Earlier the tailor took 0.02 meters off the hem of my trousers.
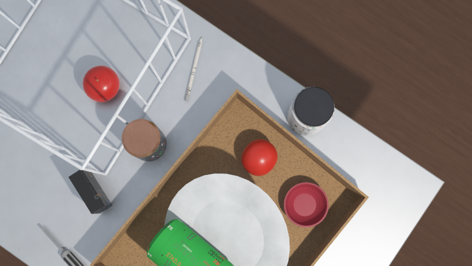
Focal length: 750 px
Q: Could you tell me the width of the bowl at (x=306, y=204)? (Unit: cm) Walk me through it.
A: Depth: about 136.3 cm
Edge pixels: (284, 205), (328, 205)
Size in the image = 328 - 284 = 44 px
Real size = depth * size in the image / focal length = 136.3 * 44 / 750 = 8.0 cm
